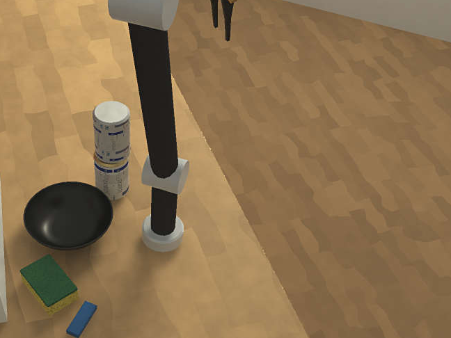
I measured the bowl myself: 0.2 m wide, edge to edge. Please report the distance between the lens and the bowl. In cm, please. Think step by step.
Actual size = 20.0 cm (given)
Edge pixels: (24, 216), (112, 216)
Apparent size = 112 − 24 = 88 px
Focal length ≈ 640 px
Distance = focal length × actual size ÷ apparent size = 640 × 20.0 ÷ 88 = 145.5 cm
